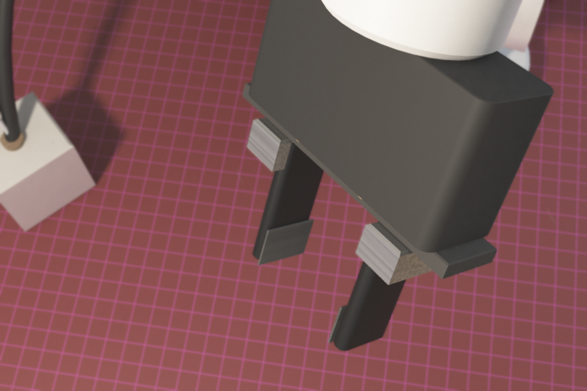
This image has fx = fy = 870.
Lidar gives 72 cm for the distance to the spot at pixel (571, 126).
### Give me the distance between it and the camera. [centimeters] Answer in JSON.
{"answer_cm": 72}

